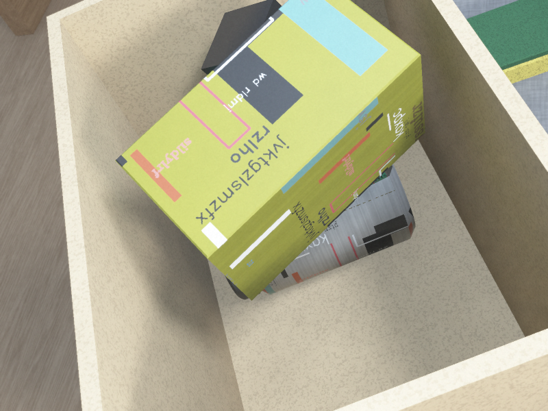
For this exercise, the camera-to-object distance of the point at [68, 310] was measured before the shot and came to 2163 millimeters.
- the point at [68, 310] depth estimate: 2163 millimeters.
